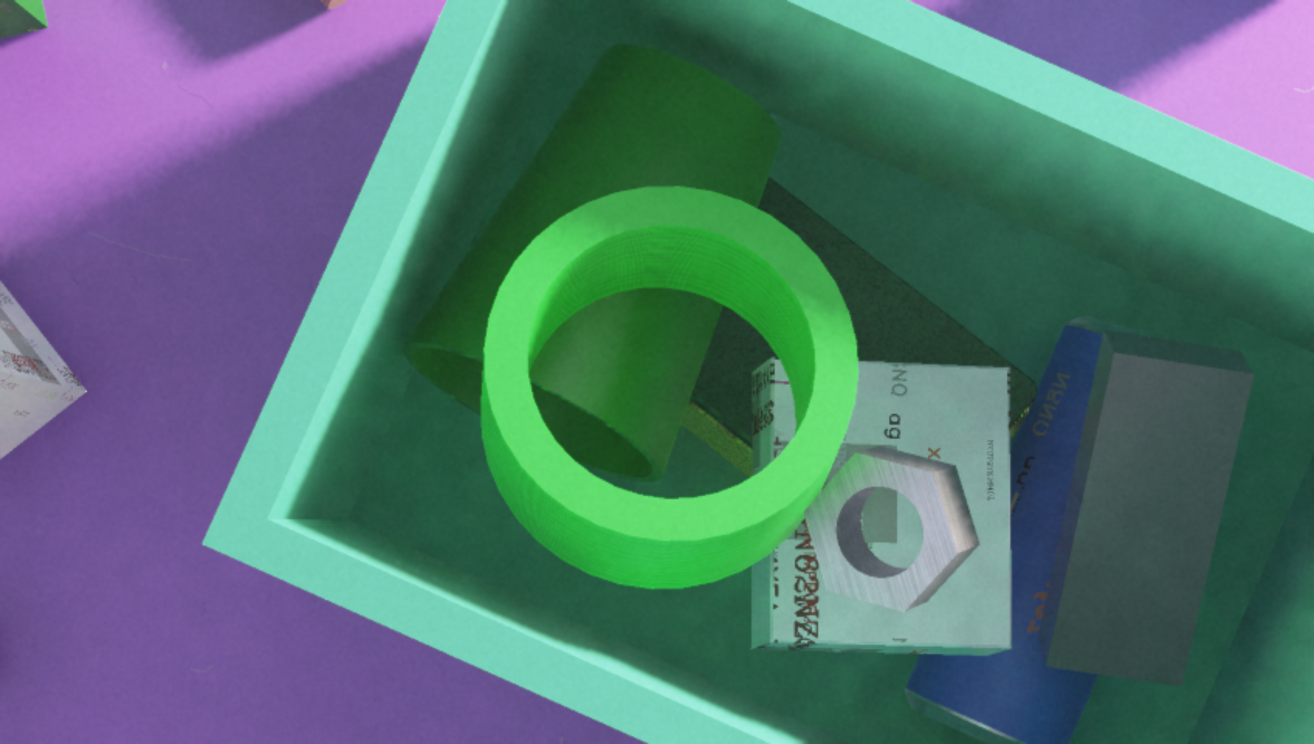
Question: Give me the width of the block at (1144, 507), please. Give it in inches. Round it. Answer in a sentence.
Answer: Width-wise, the block at (1144, 507) comes in at 2 inches.

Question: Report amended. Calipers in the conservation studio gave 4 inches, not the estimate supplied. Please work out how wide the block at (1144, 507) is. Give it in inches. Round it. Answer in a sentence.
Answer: The physical width of the block at (1144, 507) comes out to 4 inches.

